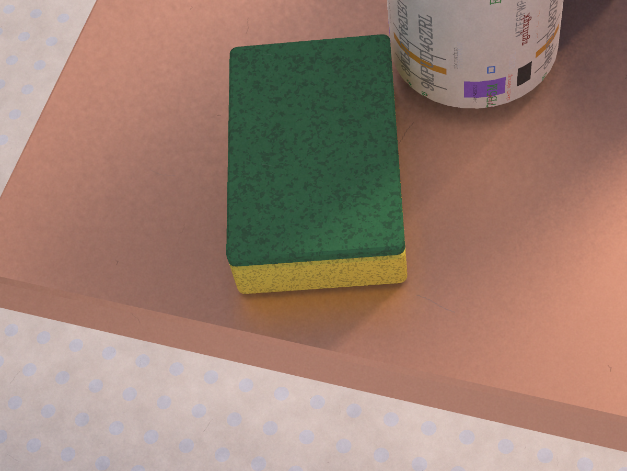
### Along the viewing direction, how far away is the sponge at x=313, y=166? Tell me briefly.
Seen from the camera, the sponge at x=313, y=166 lies at a depth of 456 mm.

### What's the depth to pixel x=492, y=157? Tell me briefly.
Pixel x=492, y=157 has a depth from the camera of 485 mm.

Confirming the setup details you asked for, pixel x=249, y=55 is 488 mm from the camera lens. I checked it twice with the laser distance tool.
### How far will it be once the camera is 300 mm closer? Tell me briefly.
It works out to 188 mm.

